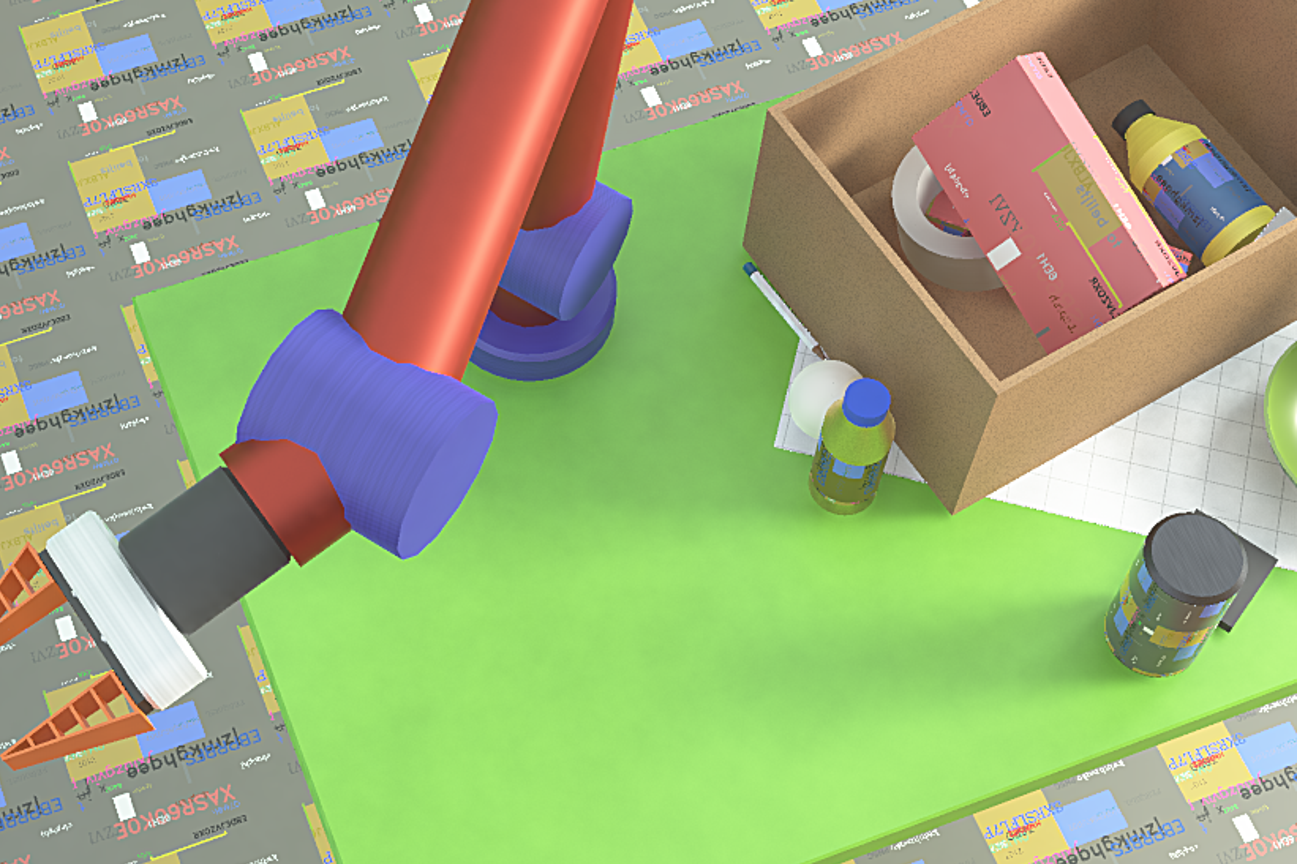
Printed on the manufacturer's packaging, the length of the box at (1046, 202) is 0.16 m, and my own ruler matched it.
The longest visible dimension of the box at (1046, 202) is 0.16 m.
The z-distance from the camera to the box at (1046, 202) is 1.5 m.
